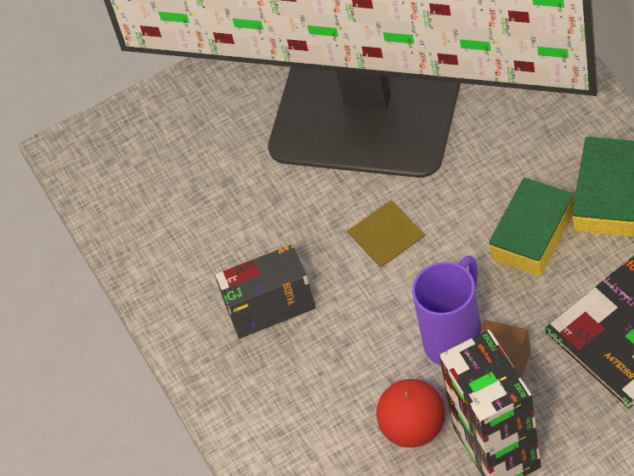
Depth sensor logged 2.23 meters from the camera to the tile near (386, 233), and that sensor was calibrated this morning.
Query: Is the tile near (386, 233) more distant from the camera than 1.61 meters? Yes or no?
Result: yes
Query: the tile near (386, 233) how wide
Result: 0.06 meters
